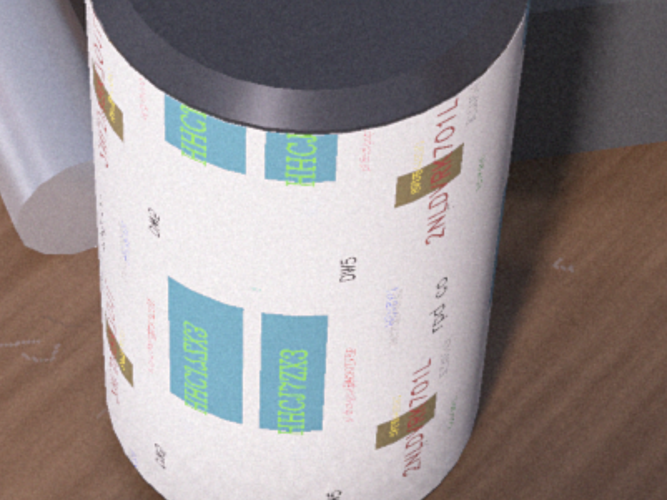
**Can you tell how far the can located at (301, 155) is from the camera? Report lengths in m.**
0.423

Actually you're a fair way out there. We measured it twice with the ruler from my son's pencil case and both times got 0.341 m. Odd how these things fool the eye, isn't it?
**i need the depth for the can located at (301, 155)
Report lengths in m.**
0.341

